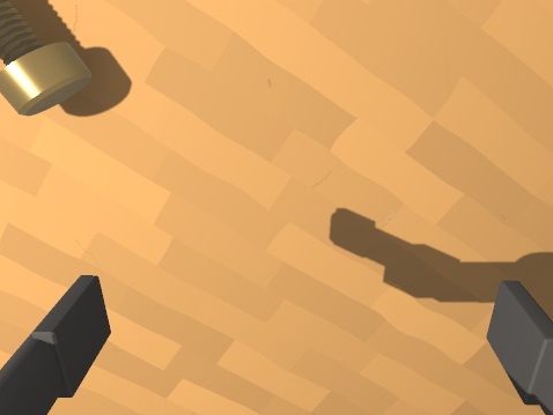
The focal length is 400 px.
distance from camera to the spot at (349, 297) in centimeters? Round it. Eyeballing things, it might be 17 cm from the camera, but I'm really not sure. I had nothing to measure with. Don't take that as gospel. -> 26 cm.
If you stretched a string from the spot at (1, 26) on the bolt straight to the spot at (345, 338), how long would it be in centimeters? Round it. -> 25 cm.
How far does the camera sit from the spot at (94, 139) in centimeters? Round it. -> 22 cm.
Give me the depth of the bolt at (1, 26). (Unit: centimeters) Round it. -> 18 cm.
